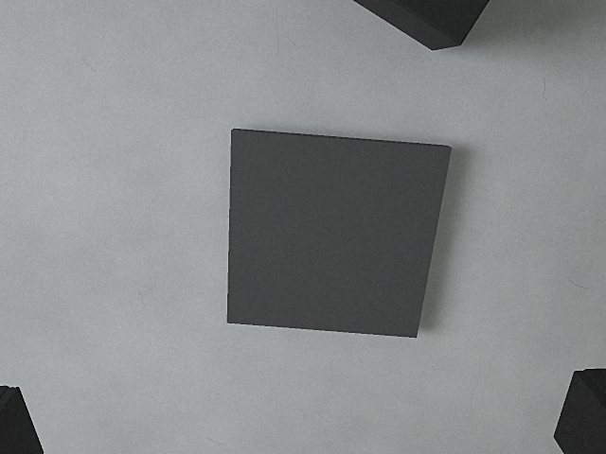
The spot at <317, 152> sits 16.3 cm from the camera.
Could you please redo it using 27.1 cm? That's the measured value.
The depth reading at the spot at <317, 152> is 27.1 cm.
